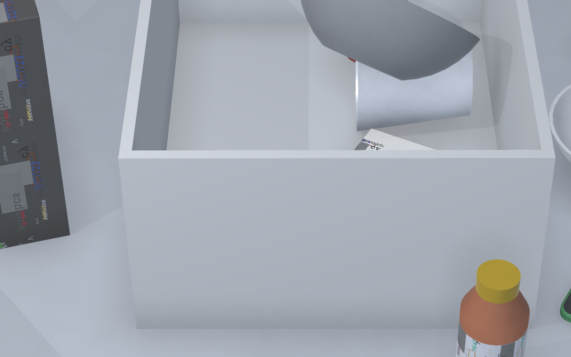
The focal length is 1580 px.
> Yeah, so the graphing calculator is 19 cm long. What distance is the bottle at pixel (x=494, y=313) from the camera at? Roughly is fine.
108 cm
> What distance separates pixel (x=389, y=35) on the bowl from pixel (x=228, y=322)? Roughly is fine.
25 cm
